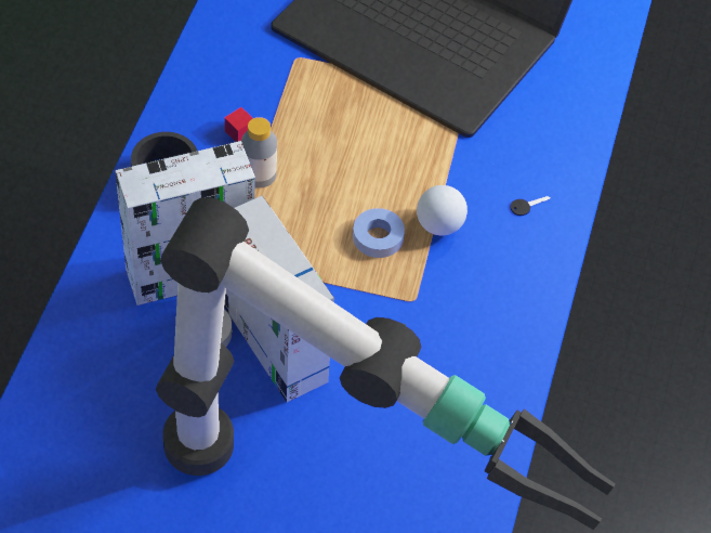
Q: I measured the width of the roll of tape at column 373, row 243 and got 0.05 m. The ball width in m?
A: 0.05
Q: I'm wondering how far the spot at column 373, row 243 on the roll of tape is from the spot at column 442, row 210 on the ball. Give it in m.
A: 0.07
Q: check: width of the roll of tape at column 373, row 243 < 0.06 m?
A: Yes.
